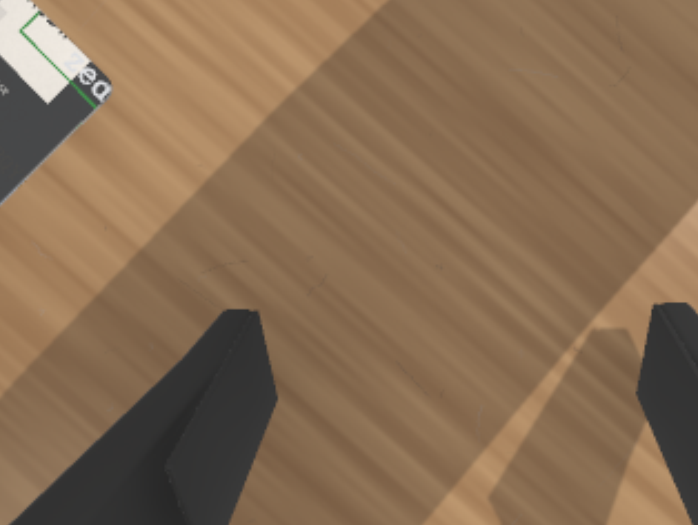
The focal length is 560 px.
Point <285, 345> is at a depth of 13 centimetres.
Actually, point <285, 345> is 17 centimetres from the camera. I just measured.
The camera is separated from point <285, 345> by 17 centimetres.
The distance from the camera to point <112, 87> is 18 centimetres.
